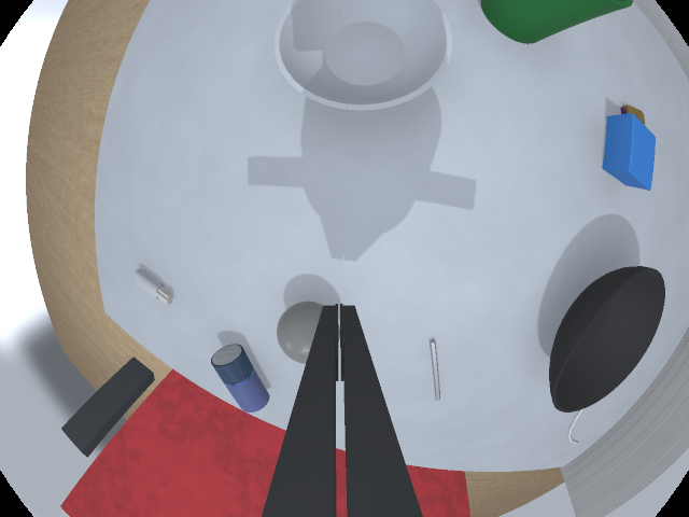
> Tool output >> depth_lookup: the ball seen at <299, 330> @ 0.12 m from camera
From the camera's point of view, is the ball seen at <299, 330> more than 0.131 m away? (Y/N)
N
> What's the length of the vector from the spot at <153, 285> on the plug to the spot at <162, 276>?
Approx. 0.011 m
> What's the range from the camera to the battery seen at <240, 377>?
Approx. 0.155 m
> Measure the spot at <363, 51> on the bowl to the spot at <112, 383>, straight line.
Approx. 2.008 m
